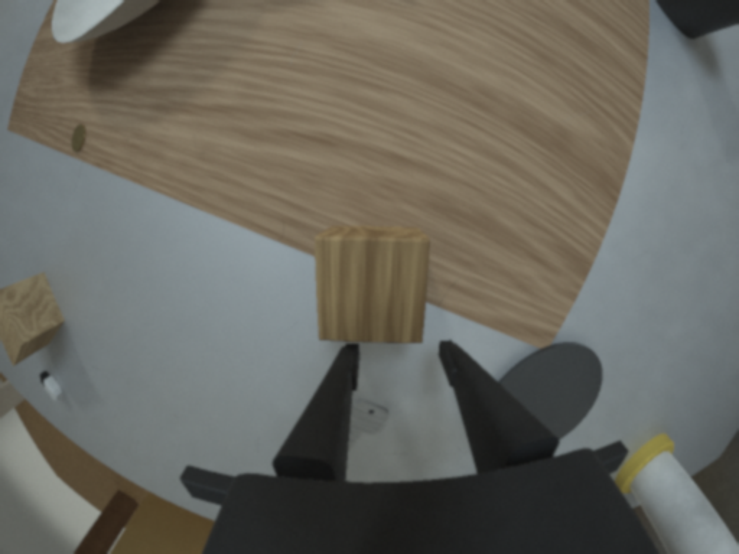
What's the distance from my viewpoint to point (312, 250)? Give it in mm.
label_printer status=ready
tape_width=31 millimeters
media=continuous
149
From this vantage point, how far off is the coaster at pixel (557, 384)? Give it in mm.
162
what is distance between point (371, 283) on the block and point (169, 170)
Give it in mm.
140
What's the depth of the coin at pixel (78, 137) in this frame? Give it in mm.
129
